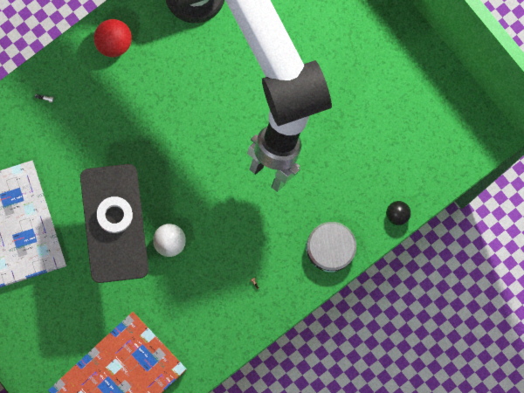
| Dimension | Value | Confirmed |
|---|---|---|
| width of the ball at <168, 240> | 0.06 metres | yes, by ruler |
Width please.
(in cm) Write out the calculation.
Actual size = 6.0 cm (given)
So the width is 6.0 cm.
